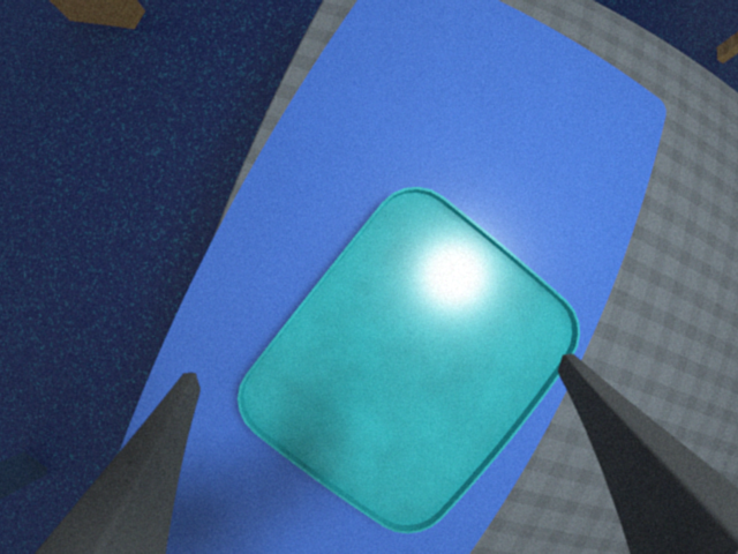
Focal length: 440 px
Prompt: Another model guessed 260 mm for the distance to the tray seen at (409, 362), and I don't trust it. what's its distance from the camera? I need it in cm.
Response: 36.2 centimeters

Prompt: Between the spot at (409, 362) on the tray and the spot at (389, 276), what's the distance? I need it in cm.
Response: 7.5 centimeters

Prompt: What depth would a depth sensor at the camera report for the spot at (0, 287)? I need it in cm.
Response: 128.1 centimeters

